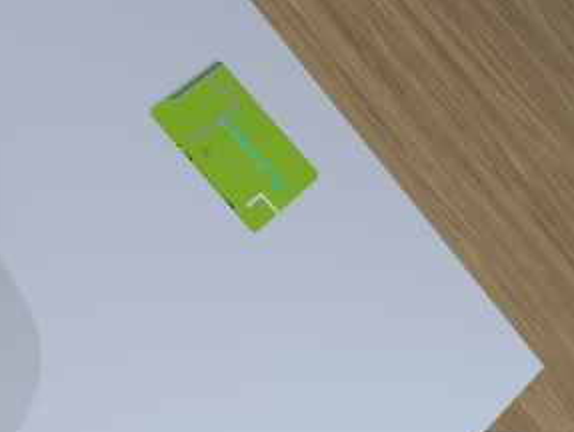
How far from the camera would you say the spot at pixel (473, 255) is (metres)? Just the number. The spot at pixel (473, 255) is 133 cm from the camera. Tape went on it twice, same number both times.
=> 1.33
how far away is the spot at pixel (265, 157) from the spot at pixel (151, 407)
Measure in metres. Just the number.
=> 0.147
